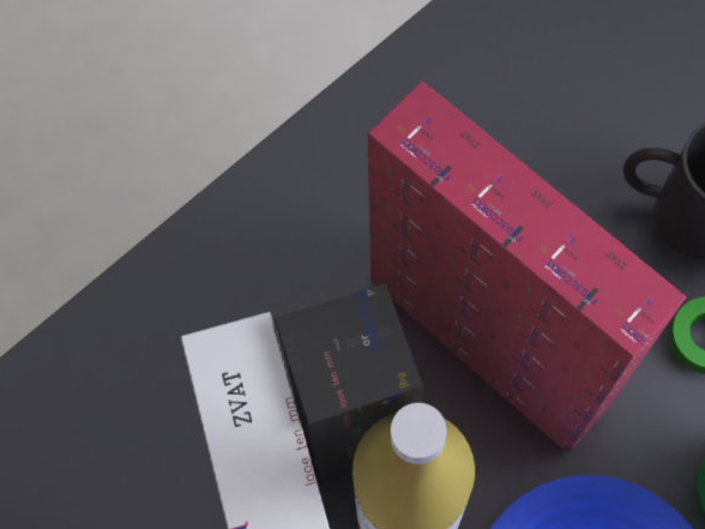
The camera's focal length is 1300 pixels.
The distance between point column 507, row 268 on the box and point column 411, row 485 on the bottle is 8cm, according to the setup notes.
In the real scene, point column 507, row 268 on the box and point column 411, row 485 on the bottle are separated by 8cm, point to point.
